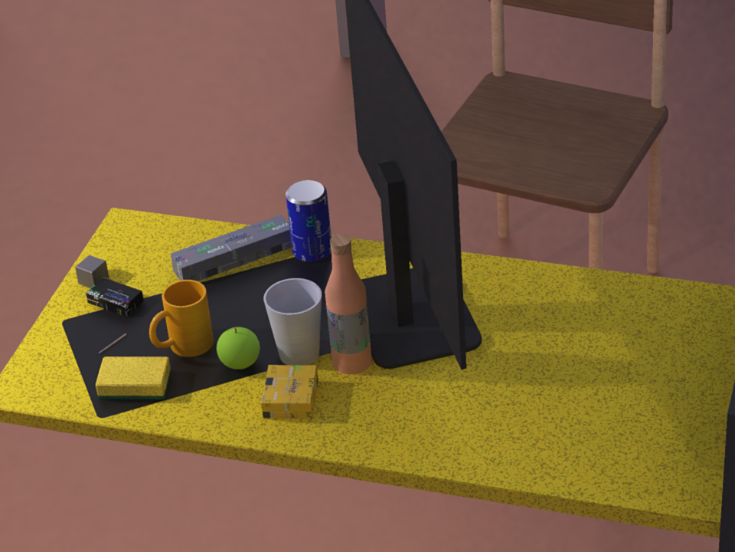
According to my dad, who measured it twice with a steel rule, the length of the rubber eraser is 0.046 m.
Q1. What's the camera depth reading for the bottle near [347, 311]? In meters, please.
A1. 2.81 m

